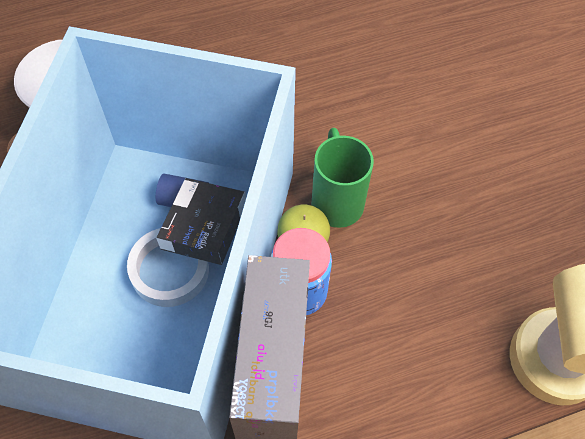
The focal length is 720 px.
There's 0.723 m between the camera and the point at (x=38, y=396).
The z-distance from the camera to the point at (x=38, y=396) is 0.723 m.
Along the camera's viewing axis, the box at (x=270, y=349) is 0.638 m out.
